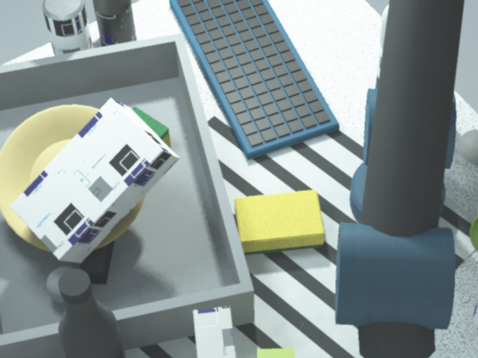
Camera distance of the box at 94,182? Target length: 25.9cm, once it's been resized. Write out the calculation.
True span ≈ 17.6 cm
Opposite edges: (39, 239), (147, 126)
Span in the image = √((147 - 39)² + (239 - 126)²) = 156 px
Focal length ≈ 1080 px
Distance = focal length · true span / span in the image = 1080 · 17.6 / 156 = 121.8 cm
